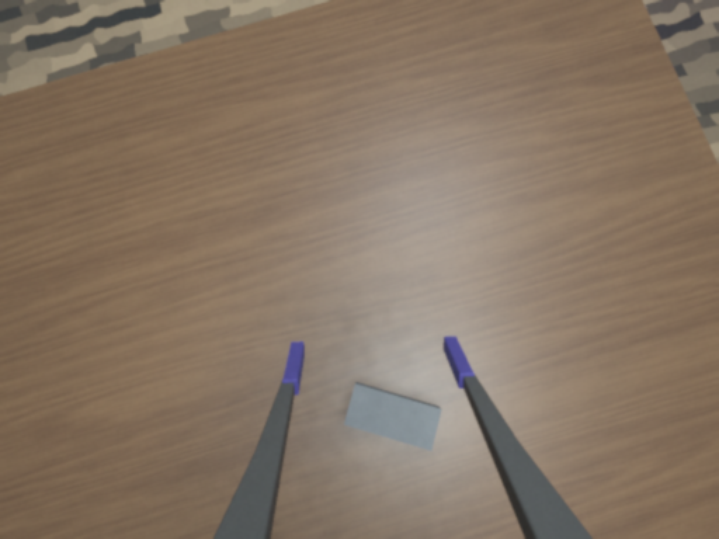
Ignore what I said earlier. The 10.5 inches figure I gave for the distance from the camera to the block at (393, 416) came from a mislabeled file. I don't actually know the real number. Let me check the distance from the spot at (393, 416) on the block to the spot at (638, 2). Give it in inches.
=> 18
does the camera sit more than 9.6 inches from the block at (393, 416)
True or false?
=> True.
